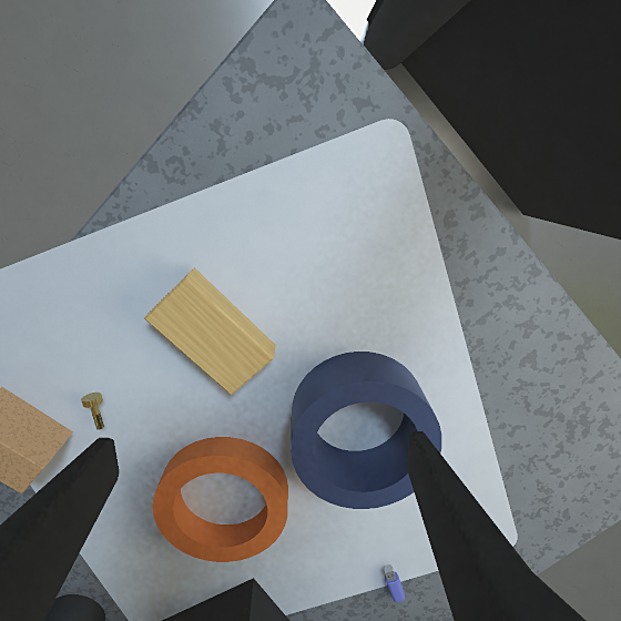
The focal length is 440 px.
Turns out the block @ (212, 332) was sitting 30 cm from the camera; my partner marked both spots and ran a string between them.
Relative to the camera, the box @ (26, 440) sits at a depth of 31.7 cm.
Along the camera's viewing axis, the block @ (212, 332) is 30 cm out.
